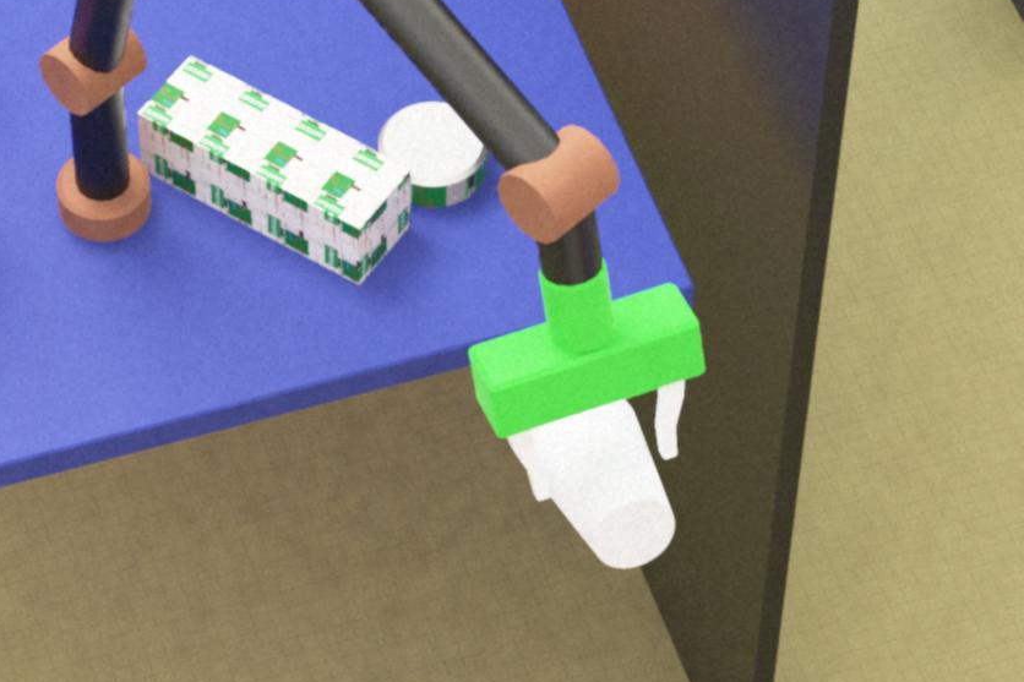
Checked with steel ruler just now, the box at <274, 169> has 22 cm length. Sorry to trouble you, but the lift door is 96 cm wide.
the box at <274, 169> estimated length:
22 cm
